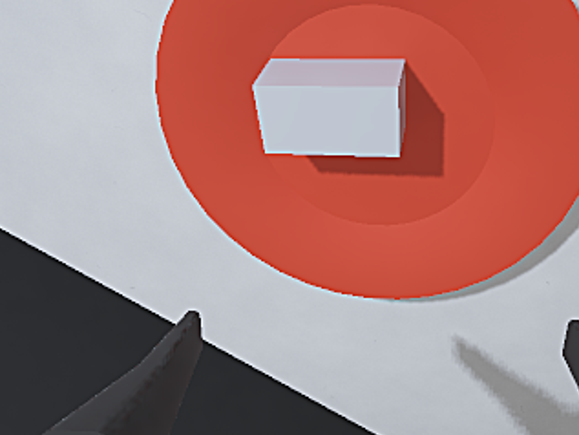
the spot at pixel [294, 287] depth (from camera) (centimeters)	32.9
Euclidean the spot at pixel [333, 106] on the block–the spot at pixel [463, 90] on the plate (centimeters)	5.5
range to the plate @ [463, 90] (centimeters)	23.2
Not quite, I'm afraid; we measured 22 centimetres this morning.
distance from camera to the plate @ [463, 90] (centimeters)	22
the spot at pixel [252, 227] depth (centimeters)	27.6
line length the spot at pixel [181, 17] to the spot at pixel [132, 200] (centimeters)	10.8
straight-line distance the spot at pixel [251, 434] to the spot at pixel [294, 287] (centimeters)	42.6
